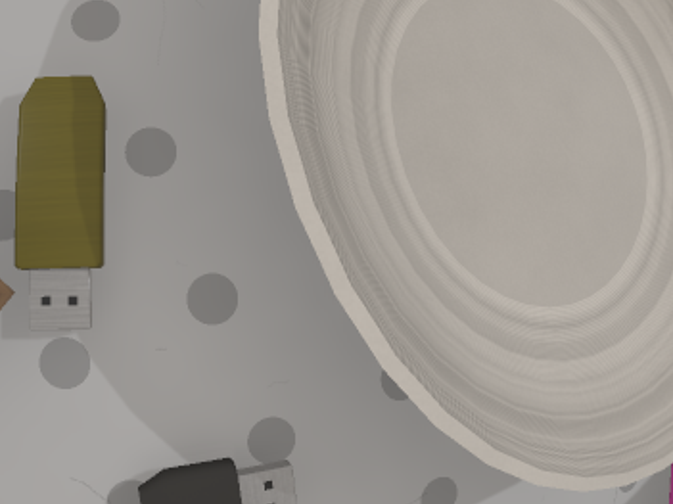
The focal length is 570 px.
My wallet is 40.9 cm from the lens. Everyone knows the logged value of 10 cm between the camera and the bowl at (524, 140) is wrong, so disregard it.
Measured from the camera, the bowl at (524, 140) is 14 cm away.
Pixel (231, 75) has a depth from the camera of 11.9 cm.
